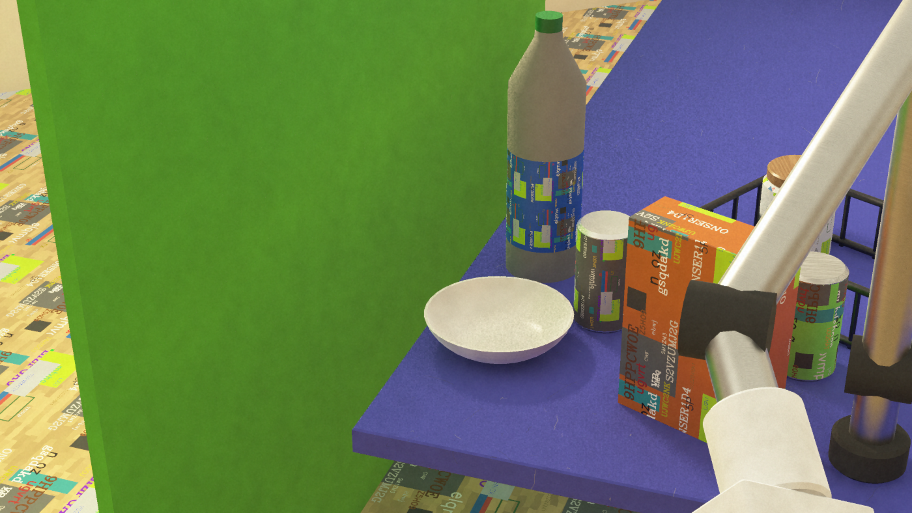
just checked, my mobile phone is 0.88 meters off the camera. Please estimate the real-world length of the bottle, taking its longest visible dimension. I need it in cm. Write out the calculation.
Depth ≈ 155.4 cm
Opposite edges: (541, 282), (549, 11)
Size in the image = √((549 - 541)² + (282 - 11)²) = 271 px
Focal length ≈ 1380 px
Physical size = depth × size in the image / focal length = 155.4 × 271 / 1380 = 30.5 cm
